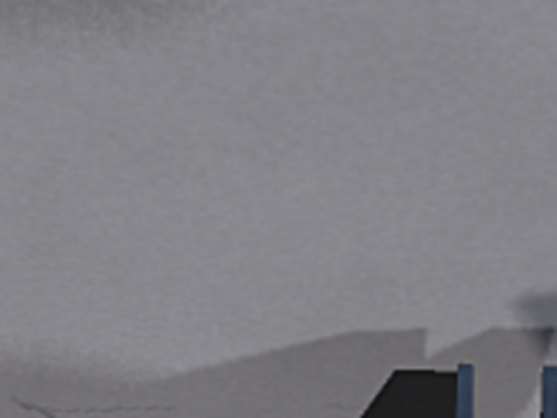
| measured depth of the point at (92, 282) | 10.3cm |
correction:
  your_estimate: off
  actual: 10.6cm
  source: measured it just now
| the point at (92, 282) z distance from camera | 10.6cm |
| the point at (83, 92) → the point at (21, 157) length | 0.8cm |
